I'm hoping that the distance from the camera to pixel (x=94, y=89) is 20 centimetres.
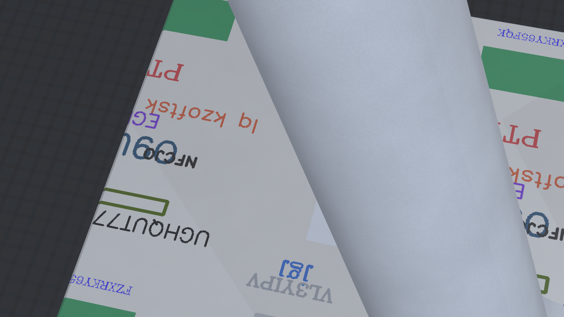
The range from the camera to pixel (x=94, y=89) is 204 centimetres.
